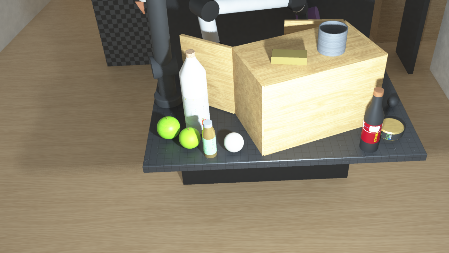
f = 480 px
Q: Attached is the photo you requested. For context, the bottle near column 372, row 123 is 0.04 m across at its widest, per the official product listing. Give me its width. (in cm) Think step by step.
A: Physical size = 4.0 cm (given)
There's nothing to calculate: the width is 4.0 cm.
